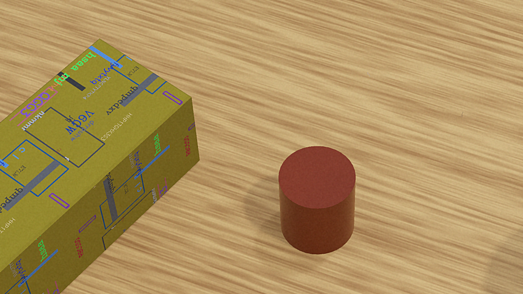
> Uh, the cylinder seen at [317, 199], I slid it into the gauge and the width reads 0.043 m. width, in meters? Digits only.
0.043
